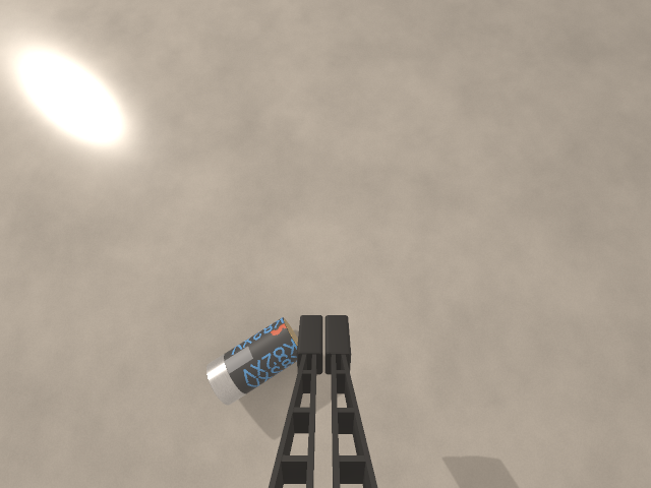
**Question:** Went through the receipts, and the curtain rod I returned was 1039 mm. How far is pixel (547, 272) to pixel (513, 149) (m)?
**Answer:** 0.09 m

